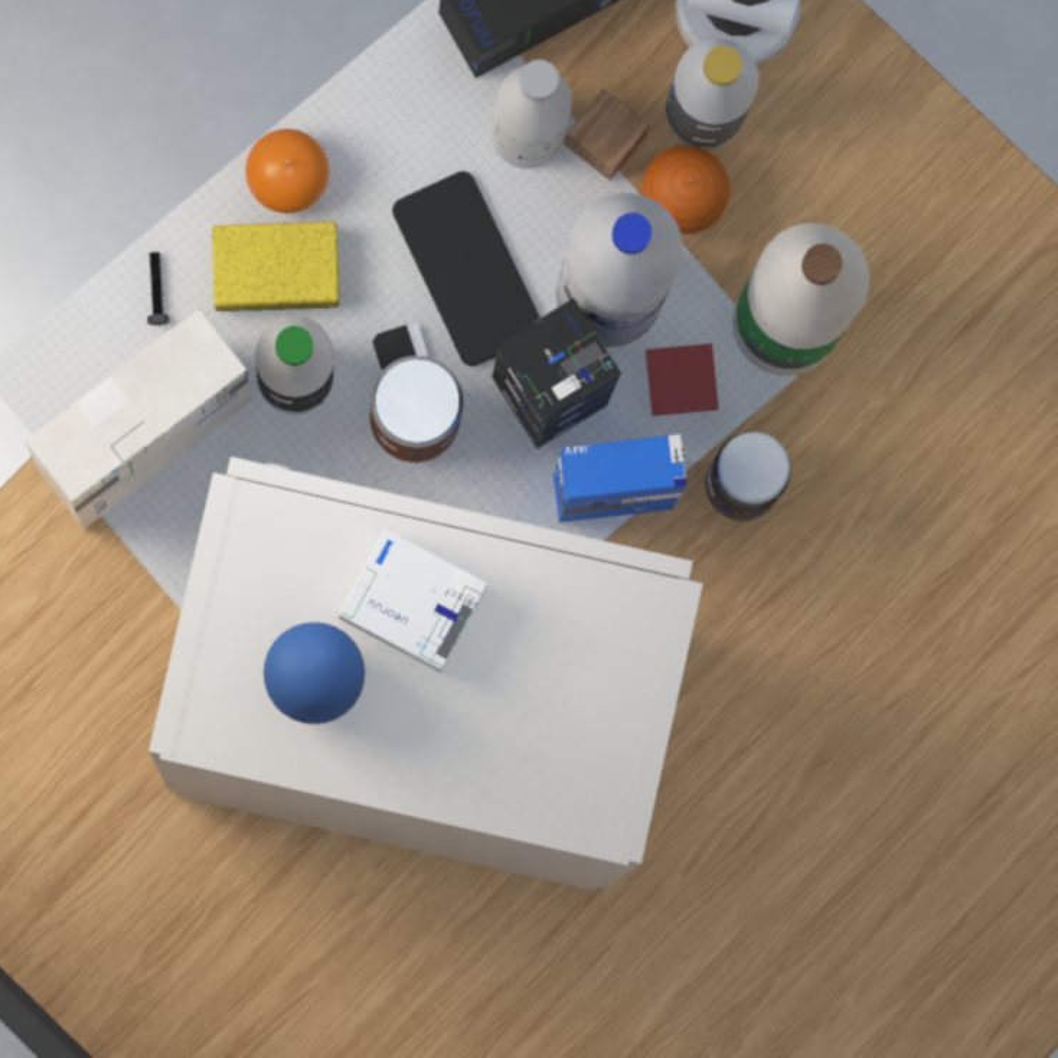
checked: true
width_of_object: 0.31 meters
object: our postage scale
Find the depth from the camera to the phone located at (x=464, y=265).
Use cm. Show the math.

Actual size ≈ 7.4 cm
Edge pixels: (426, 287), (507, 249)
Size in the image = √((507 − 426)² + (287 − 249)²) = 89 px
Focal length ≈ 5140 px
Distance from the camera = focal length × actual size ÷ size in the image = 5140 × 7.4 ÷ 89 = 427.4 cm
